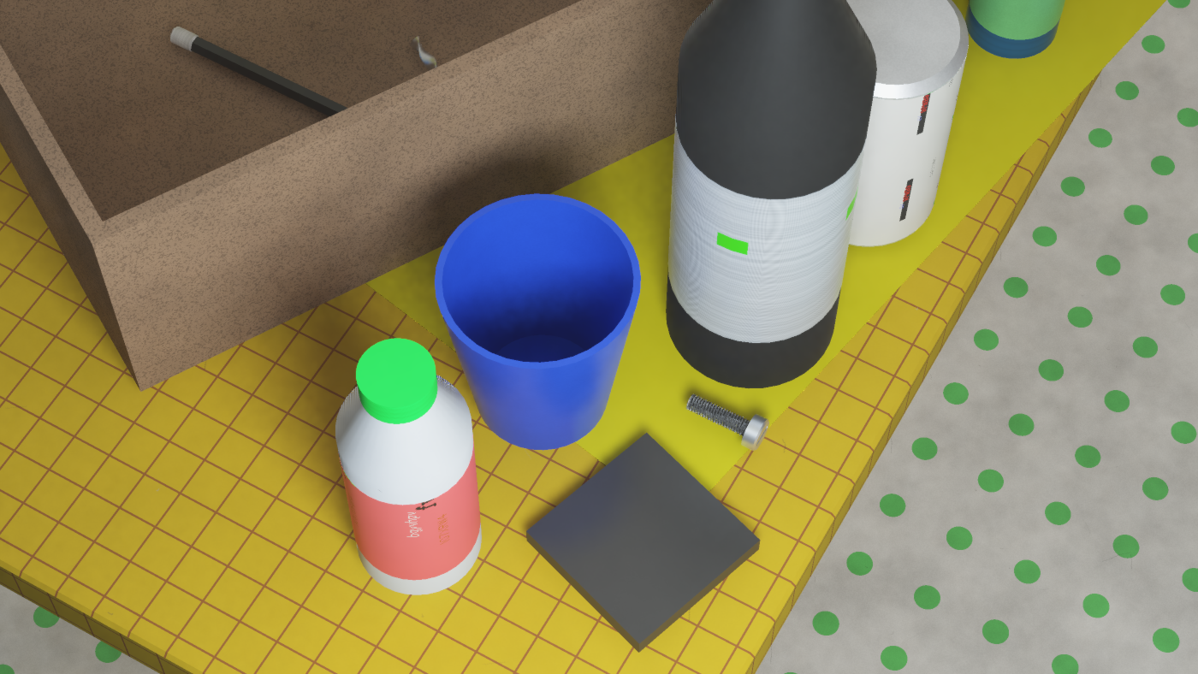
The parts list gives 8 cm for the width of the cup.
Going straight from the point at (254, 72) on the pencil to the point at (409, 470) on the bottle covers 29 cm.
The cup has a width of 8 cm.
